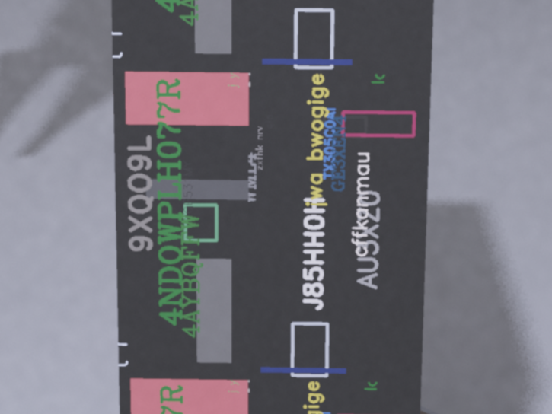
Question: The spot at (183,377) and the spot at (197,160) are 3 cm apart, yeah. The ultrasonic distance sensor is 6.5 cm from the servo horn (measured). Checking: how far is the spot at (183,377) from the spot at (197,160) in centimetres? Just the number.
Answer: 3

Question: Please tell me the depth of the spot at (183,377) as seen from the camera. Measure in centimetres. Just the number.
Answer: 24.2

